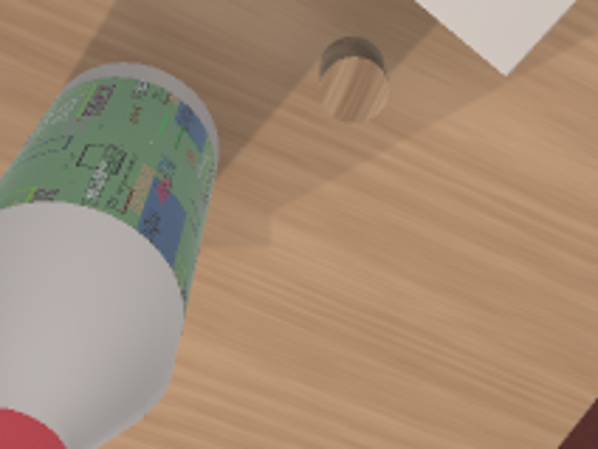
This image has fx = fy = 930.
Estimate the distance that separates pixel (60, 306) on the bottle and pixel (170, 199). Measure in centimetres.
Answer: 6.3 cm
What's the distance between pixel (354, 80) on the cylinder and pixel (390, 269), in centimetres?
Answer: 9 cm
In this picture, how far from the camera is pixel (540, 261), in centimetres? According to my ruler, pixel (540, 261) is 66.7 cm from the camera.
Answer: 66.7 cm
